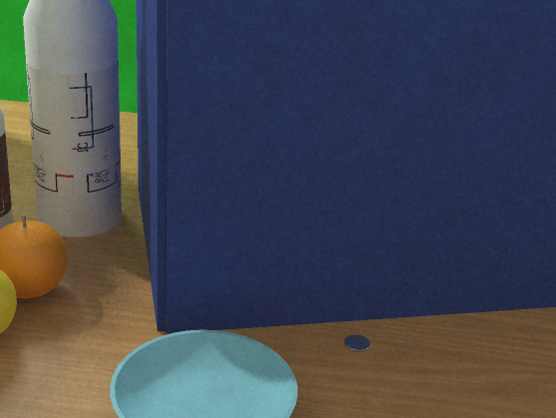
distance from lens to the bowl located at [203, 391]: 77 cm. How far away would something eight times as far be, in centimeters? 616 cm.
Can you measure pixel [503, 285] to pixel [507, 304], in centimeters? About 2.6 cm.
